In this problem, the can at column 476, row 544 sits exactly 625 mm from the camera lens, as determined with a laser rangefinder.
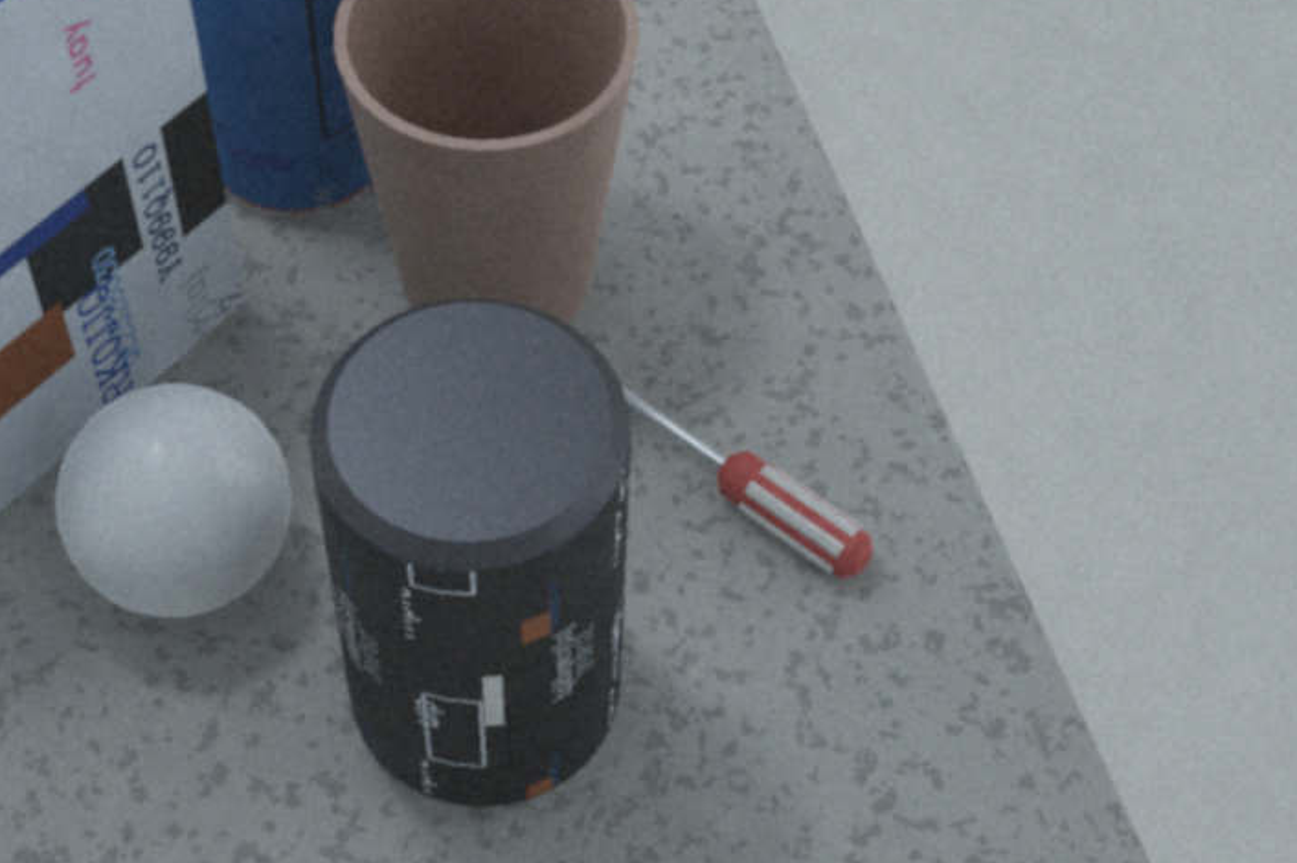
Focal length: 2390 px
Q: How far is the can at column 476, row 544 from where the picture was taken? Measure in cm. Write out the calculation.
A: Distance: about 62.5 cm (your figure)
No estimate is needed, so the answer is 62.5 cm.
